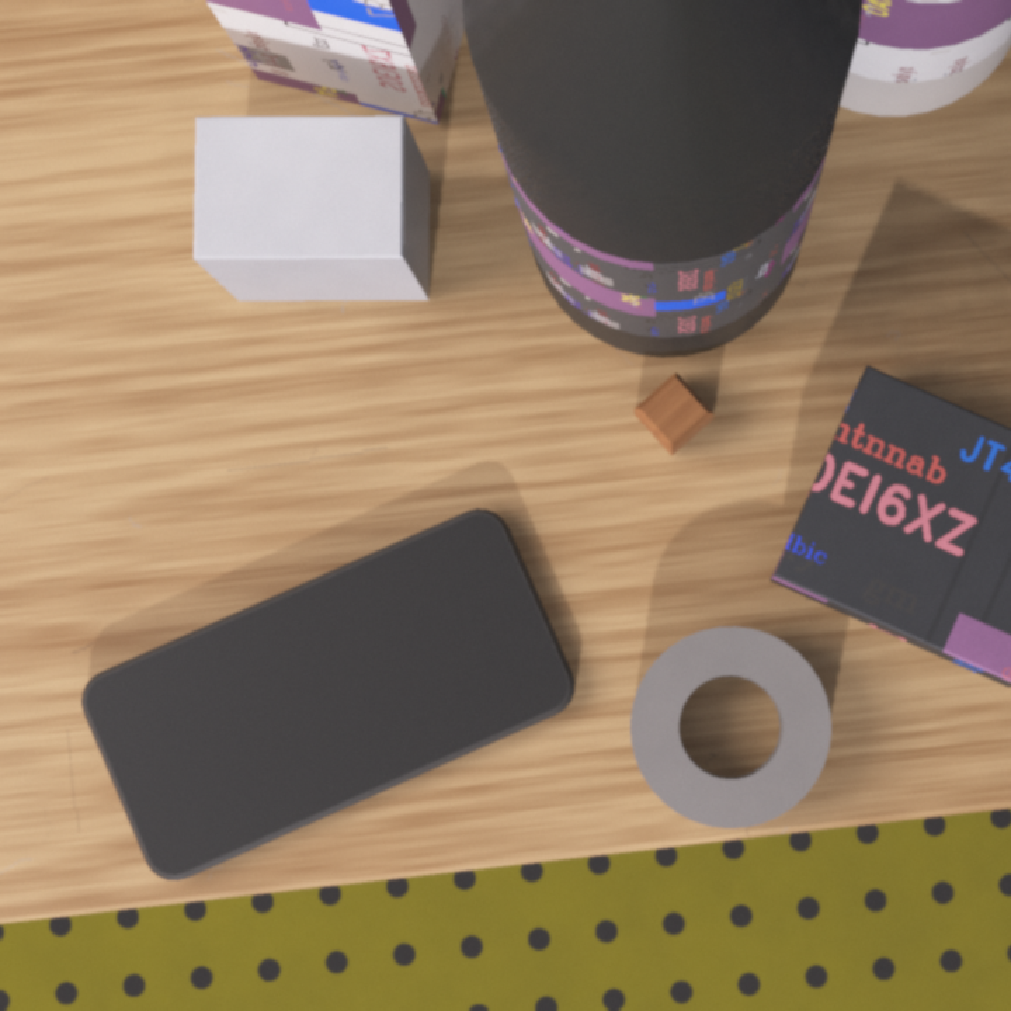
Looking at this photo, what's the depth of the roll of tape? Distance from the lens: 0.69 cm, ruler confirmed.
About 0.69 metres, going by the photo. Is 0.69 cm a typo?
